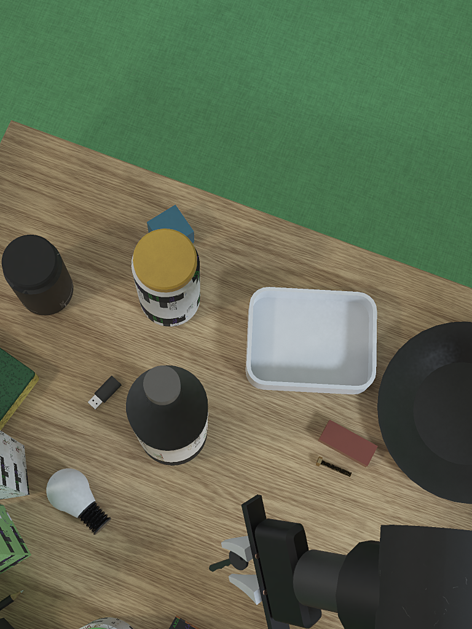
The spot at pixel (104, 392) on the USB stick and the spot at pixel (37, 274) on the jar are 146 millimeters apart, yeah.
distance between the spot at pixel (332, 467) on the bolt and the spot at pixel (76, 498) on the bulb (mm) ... 252
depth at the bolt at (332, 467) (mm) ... 961
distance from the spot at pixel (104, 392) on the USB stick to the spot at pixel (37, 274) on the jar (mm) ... 146
